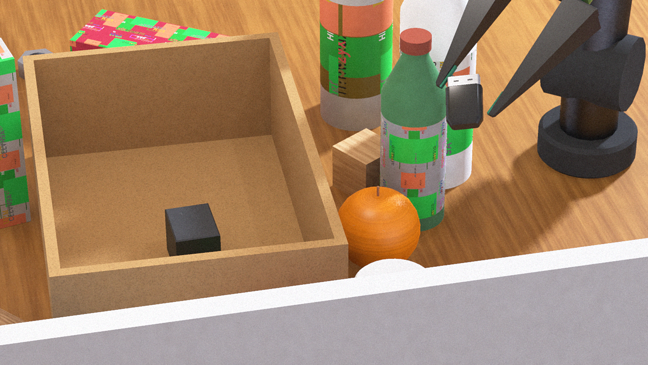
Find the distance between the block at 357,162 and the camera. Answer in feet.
The range from the camera to the block at 357,162 is 6.6 ft.
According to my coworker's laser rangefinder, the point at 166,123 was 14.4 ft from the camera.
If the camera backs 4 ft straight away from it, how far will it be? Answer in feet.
Going by the figure you gave, it's 18.4 ft.
